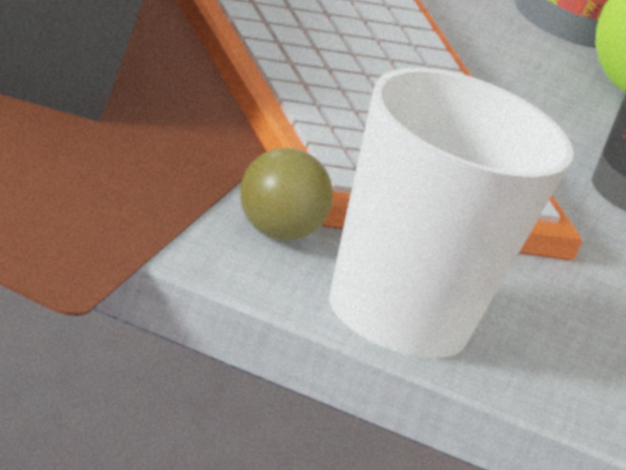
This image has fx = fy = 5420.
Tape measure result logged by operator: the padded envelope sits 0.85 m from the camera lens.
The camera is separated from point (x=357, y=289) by 2.3 m.
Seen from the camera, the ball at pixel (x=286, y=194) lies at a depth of 2.3 m.
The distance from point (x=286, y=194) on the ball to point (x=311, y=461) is 0.9 m.
